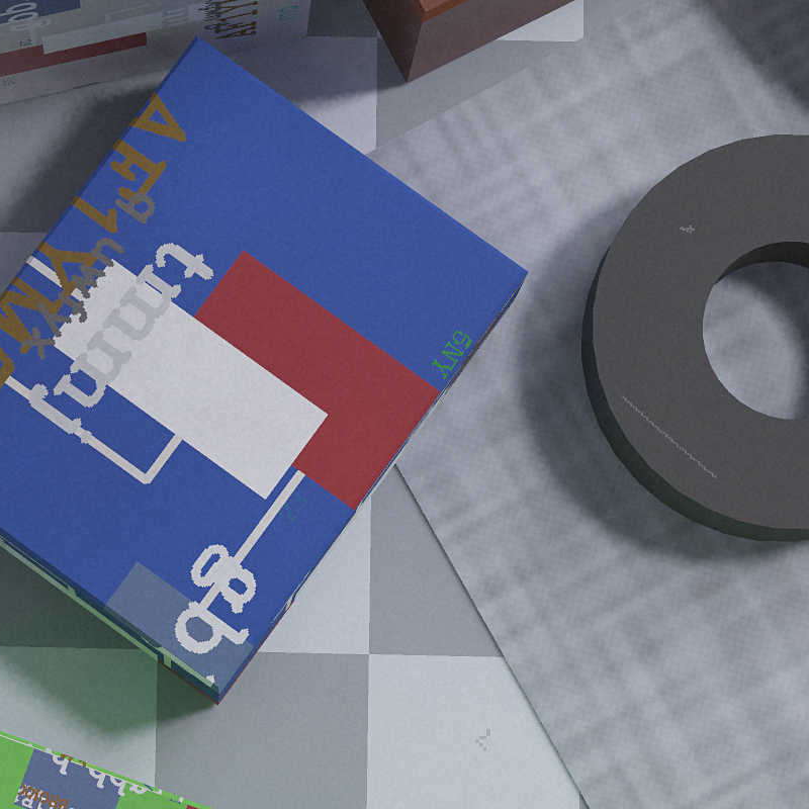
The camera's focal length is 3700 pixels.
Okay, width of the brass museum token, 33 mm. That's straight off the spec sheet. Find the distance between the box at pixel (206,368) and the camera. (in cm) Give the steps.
Physical size ≈ 7.3 cm
Endpoints: (39, 244), (375, 490)
Apparent size = sqrt((375 - 39)^2 + (490 - 244)^2) = 416 px
Depth = focal length * physical size / apparent size = 3700 * 7.3 / 416 = 64.9 cm
